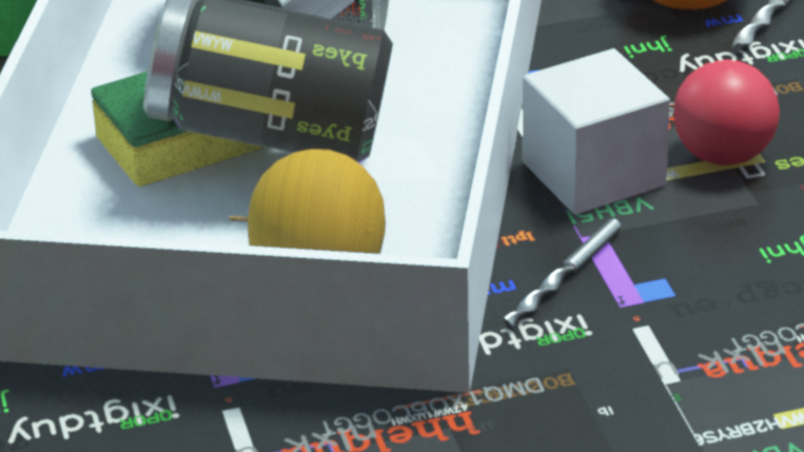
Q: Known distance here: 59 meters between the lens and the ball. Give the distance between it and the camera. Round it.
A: 59 meters can't be right. It looks like about 1.3 meters.
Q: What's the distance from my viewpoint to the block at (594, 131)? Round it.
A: Roughly 1.3 meters.
